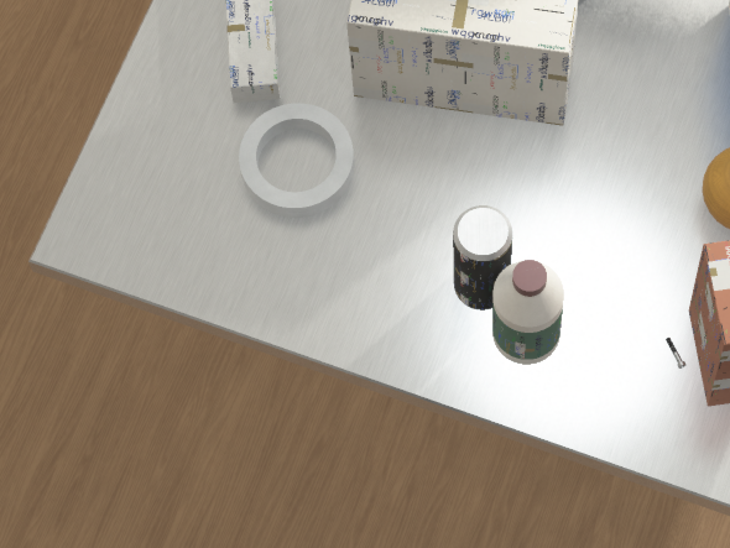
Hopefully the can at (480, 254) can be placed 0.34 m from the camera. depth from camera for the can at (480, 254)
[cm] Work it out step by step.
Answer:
Physical size ≈ 5.2 cm
Edge pixels: (453, 257), (511, 257)
Apparent size = 511 - 453 = 58 px
Focal length ≈ 2510 px
Depth = focal length * physical size / apparent size = 2510 * 5.2 / 58 = 225.0 cm
